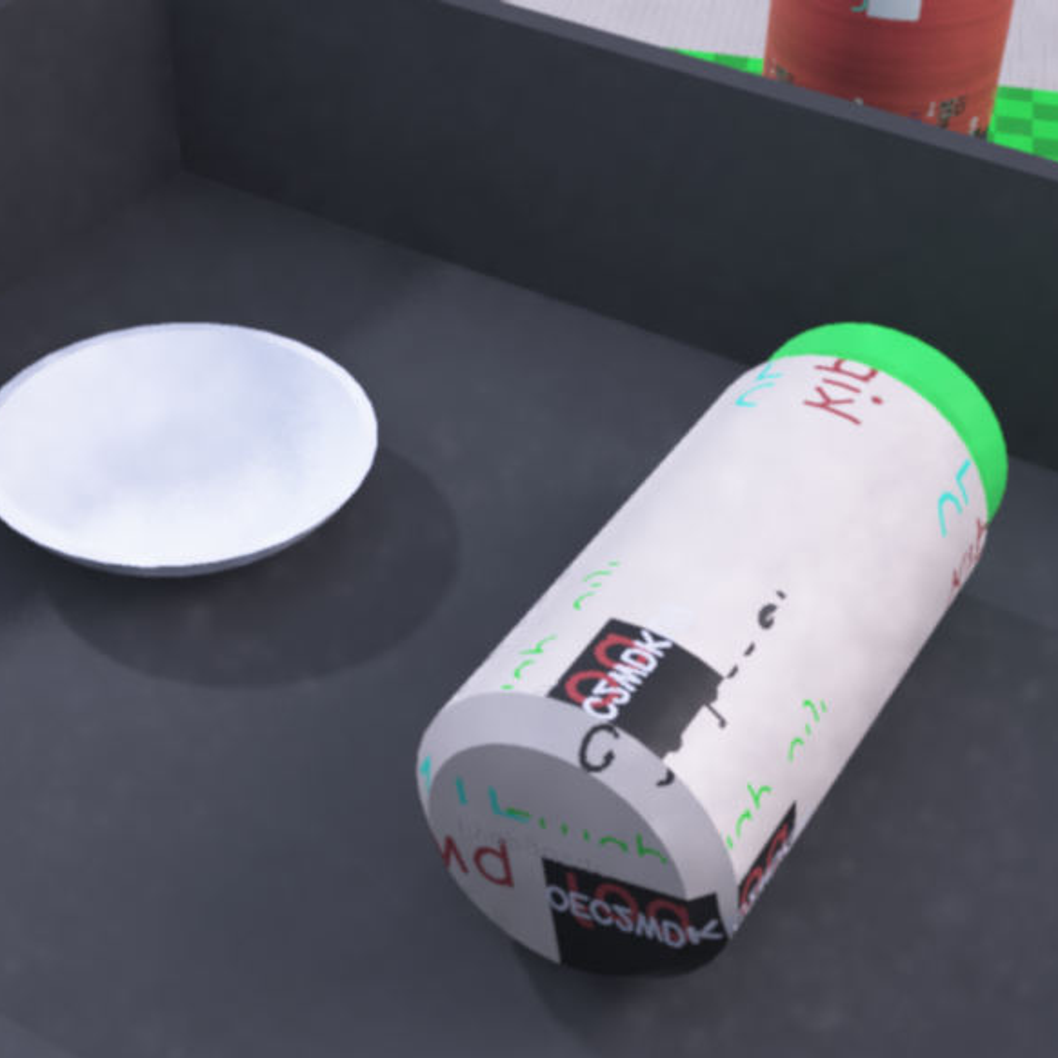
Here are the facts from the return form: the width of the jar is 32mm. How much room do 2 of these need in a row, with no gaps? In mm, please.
64mm
